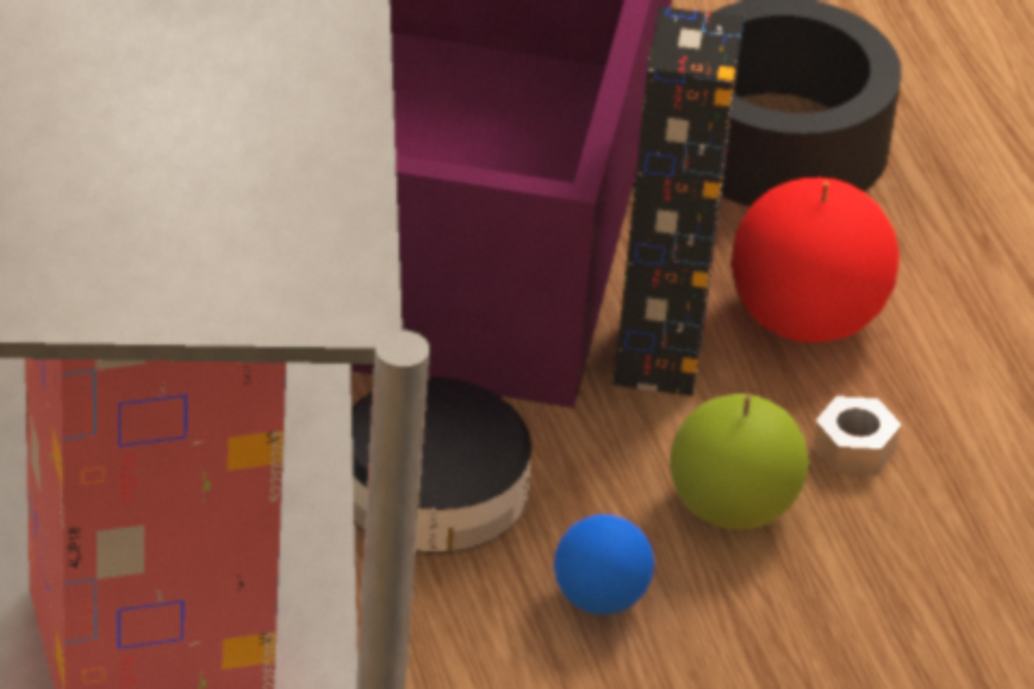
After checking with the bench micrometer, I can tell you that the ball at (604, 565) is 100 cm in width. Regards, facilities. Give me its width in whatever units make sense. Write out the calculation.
100 cm can't be right, so I'll go by the picture.
Distance ≈ 187.9 cm
Edges: (569, 599), (639, 529)
Span in pixels = sqrt((639 - 569)^2 + (599 - 529)^2) = 99 px
Focal length ≈ 4400 px
Actual span = distance * span in pixels / focal length = 187.9 * 99 / 4400 = 4.2 cm
